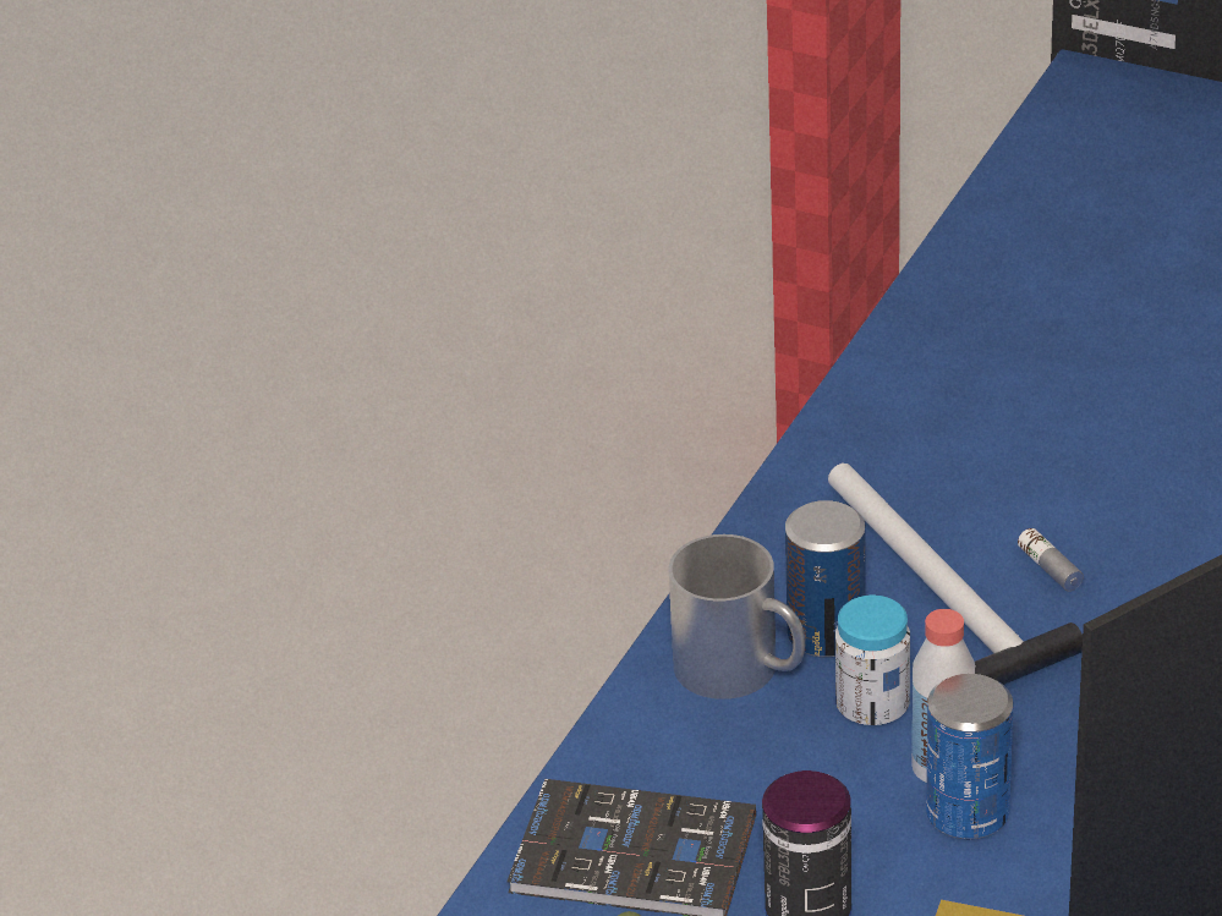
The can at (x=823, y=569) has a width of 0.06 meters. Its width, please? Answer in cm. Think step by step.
Physical span ≈ 6.0 cm (from the question)
No estimate is needed, so the answer is 6.0 cm.
